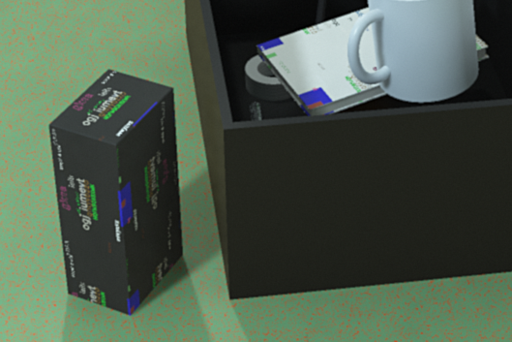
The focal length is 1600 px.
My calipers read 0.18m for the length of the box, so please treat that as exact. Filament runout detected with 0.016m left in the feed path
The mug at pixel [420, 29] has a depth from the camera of 1.21m.
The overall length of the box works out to 0.18m.
